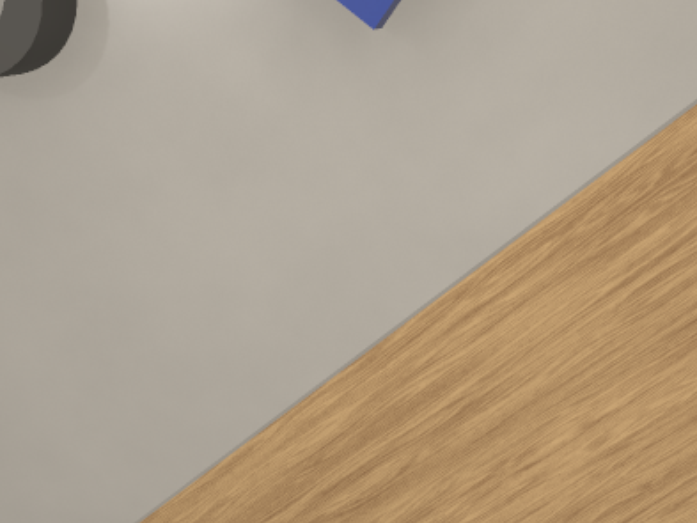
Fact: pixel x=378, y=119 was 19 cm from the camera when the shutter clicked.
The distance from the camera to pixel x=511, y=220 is 19 cm.
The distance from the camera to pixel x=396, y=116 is 19 cm.
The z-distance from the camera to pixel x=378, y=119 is 19 cm.
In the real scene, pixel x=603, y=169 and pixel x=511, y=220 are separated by 3 cm, point to point.
